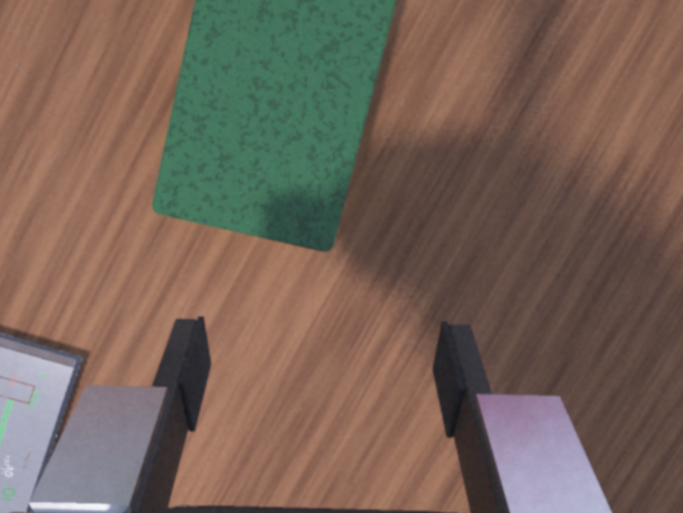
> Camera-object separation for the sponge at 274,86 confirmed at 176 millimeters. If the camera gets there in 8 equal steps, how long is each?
22 millimeters
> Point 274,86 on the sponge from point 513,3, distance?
about 114 millimeters
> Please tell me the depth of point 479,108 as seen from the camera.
about 222 millimeters
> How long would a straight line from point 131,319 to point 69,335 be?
about 26 millimeters
